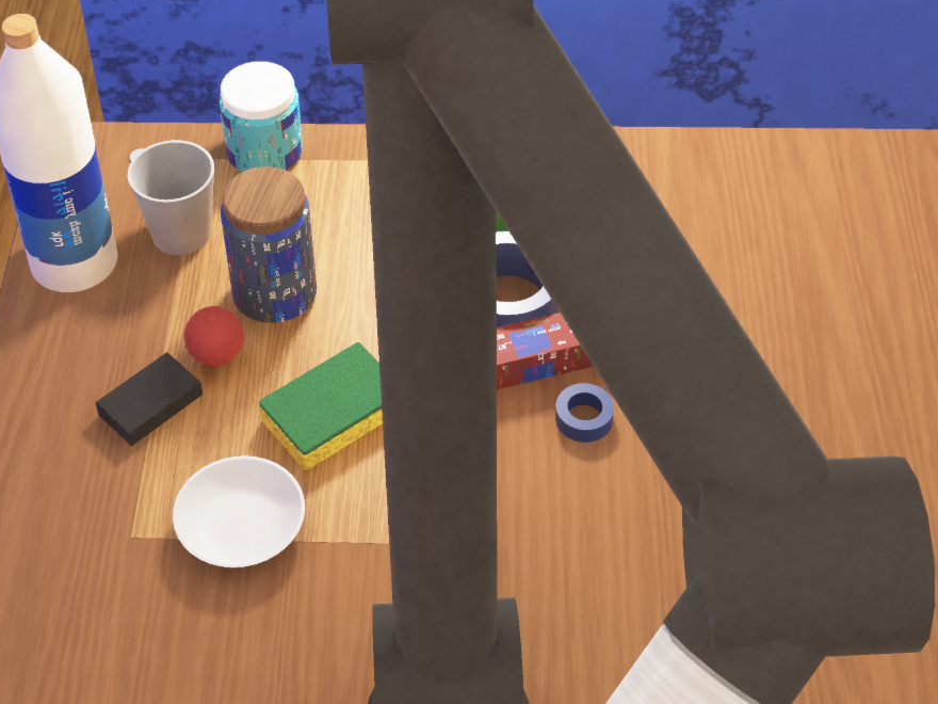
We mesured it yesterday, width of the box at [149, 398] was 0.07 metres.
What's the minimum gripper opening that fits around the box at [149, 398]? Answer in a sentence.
Measured across, the box at [149, 398] comes to 0.07 metres.
